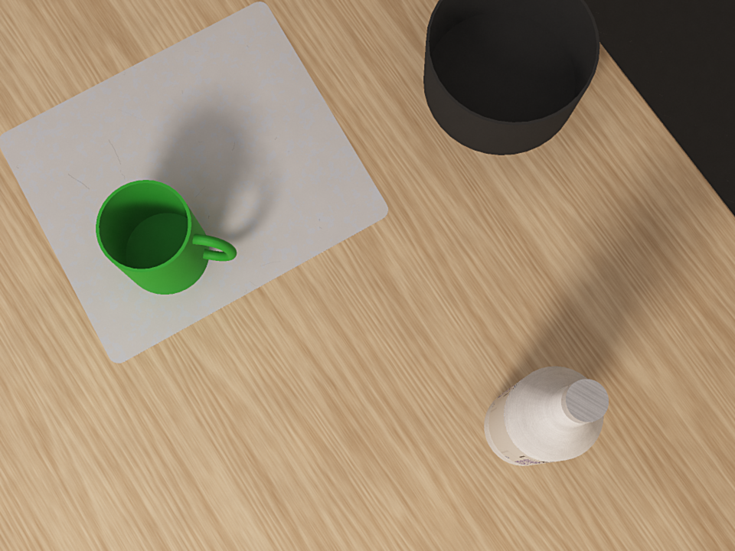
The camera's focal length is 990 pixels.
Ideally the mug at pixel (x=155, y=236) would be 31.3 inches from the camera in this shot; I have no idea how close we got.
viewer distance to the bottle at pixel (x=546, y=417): 29.8 inches.
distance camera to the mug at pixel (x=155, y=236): 40.2 inches.
